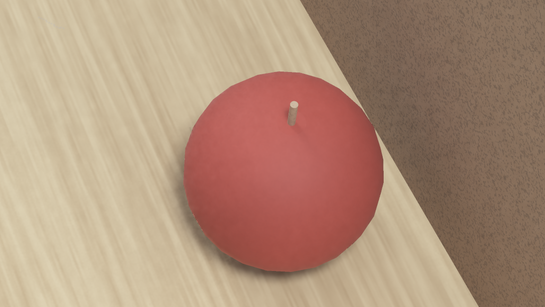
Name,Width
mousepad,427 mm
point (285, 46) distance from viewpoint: 630 mm
